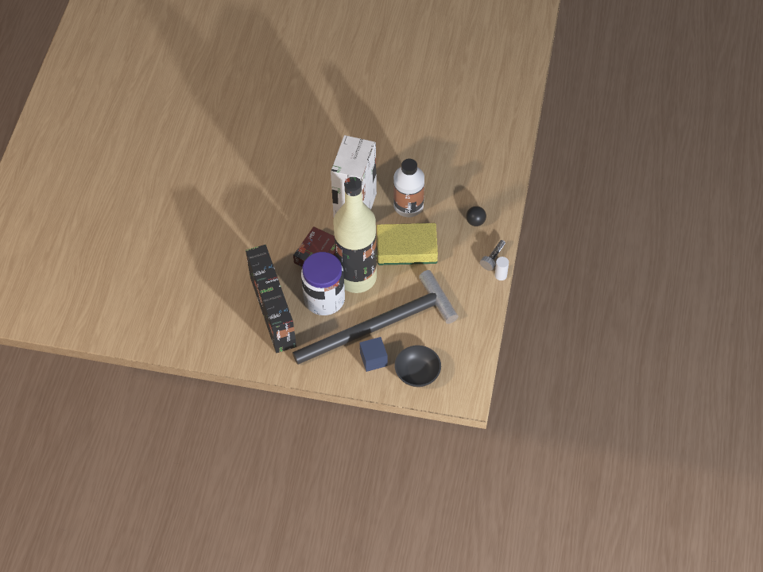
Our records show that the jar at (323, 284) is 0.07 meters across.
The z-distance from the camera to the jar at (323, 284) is 2.3 meters.
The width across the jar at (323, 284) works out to 0.07 meters.
